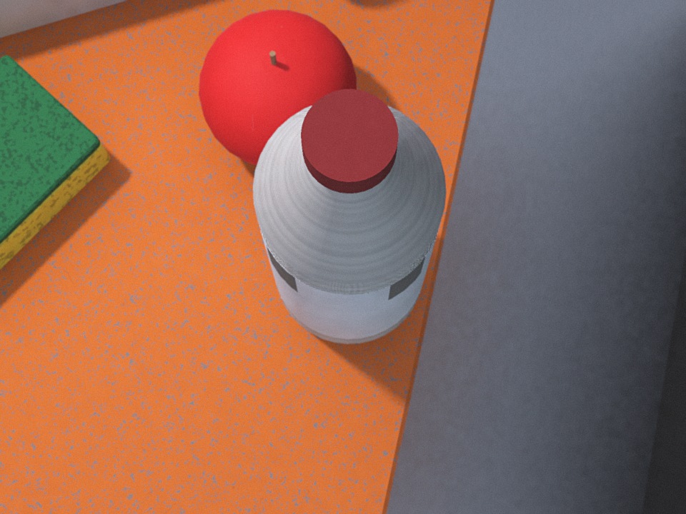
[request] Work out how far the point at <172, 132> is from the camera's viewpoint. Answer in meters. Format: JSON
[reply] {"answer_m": 0.584}
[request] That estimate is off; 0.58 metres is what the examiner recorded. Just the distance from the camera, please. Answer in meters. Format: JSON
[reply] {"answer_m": 0.58}
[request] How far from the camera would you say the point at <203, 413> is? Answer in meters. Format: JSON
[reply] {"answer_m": 0.55}
